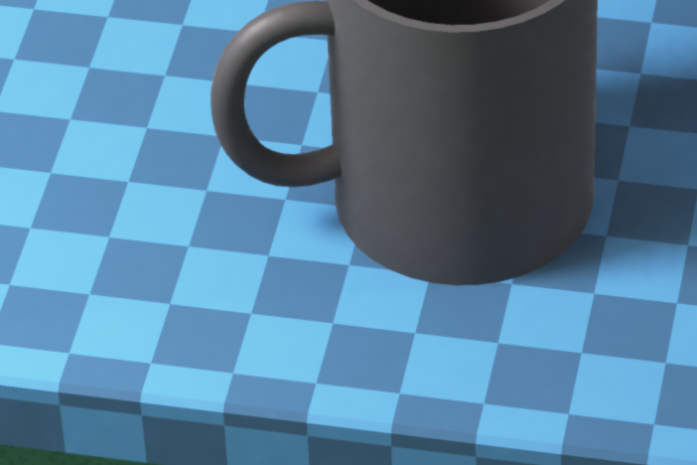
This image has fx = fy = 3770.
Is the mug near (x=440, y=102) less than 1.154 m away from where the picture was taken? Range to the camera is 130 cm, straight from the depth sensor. no
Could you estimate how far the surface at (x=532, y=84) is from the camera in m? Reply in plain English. That's 1.302 m.
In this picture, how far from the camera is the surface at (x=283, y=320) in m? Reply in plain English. It's 1.351 m away.
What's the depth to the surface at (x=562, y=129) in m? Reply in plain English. That's 1.328 m.
